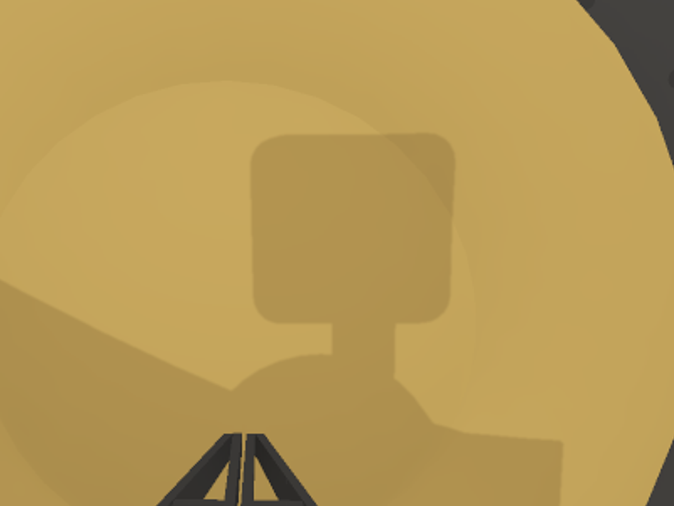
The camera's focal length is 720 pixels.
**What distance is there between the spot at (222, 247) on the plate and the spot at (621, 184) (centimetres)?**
9

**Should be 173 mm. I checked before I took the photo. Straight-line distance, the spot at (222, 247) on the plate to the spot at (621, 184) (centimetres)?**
17.3

